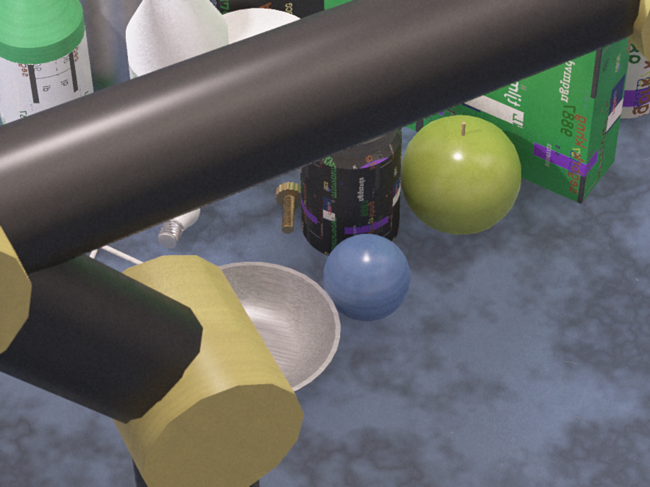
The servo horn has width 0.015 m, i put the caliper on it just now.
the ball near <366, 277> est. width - 0.05 m
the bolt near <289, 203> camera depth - 1.29 m
